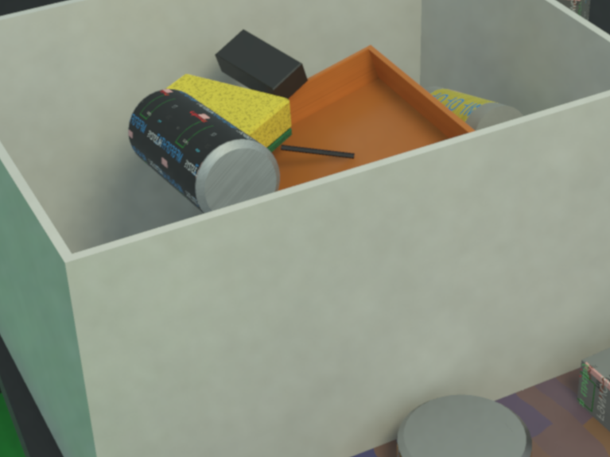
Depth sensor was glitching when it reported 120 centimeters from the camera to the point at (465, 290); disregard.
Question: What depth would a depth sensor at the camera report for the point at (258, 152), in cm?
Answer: 79.4 centimeters

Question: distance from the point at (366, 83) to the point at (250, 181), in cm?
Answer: 23.8 centimeters

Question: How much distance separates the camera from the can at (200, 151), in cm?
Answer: 79.5 centimeters

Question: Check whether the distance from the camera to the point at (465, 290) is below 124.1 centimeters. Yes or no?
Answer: yes

